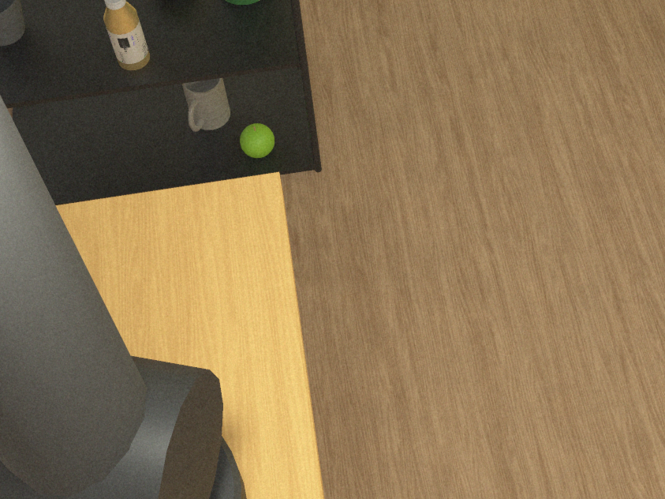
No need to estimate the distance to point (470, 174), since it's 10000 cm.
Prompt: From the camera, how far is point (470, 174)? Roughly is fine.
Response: 10000 cm can't be right. It looks like about 192 cm.

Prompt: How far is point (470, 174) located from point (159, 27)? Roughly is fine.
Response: approx. 58 cm

